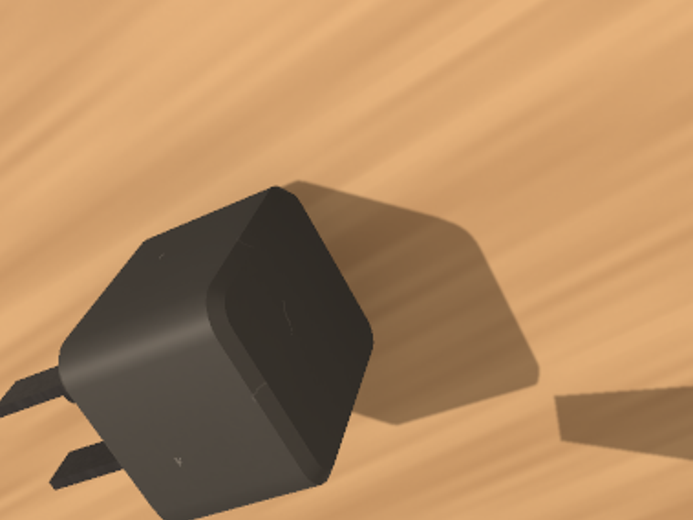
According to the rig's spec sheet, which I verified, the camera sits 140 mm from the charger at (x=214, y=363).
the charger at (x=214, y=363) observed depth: 140 mm
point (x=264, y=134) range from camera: 169 mm
